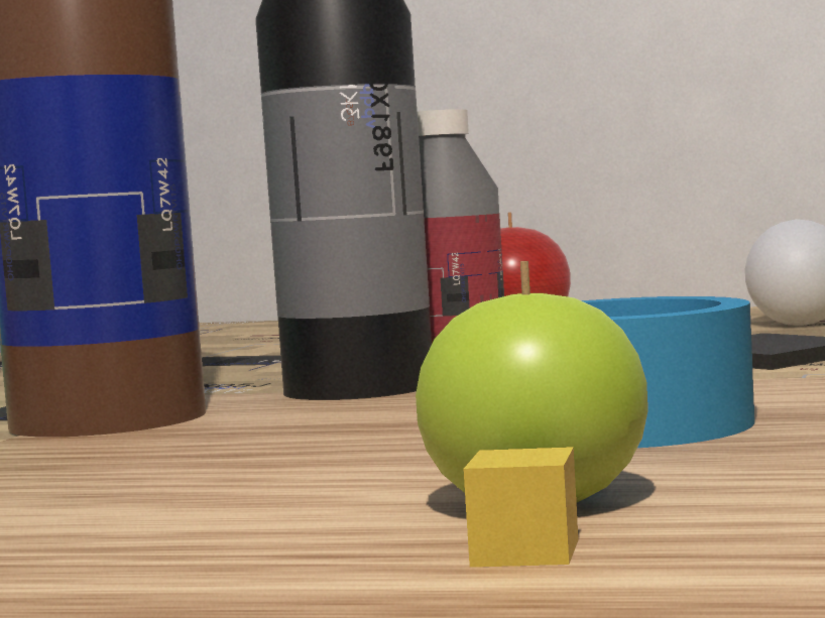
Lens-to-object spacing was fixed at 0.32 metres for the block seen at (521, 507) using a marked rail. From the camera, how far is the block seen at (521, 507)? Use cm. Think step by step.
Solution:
Depth = 32.0 cm (given)
So the depth is 32.0 cm.
